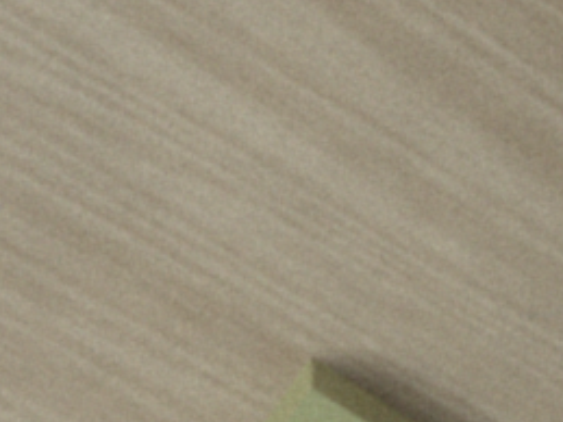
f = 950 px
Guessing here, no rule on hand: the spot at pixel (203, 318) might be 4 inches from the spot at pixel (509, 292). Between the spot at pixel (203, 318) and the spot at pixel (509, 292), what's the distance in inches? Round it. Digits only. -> 3
